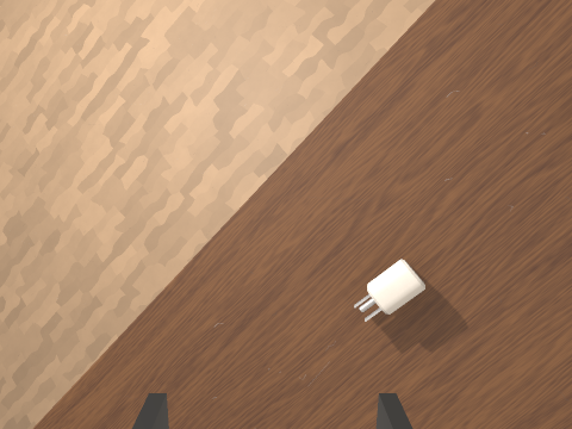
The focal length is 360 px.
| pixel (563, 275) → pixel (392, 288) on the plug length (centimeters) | 12 |
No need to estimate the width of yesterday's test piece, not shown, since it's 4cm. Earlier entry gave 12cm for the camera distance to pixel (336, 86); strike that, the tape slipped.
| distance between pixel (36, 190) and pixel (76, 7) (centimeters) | 68 |
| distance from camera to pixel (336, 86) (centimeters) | 101 |
